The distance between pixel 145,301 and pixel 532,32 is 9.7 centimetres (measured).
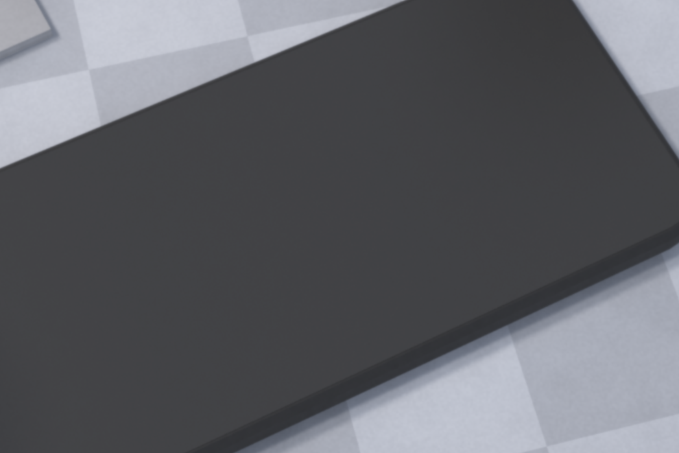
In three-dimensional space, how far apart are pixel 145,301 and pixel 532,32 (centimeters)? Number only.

9.7

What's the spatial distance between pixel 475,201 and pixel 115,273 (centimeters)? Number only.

7

